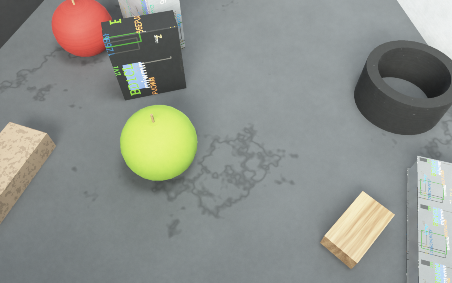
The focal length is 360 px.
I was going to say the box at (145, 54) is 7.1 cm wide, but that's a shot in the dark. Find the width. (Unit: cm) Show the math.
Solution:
Depth ≈ 38.7 cm
Opposite edges: (111, 61), (180, 49)
Size in the image = √((180 - 111)² + (61 - 49)²) = 70 px
True size = depth × size in the image / focal length = 38.7 × 70 / 360 = 7.5 cm
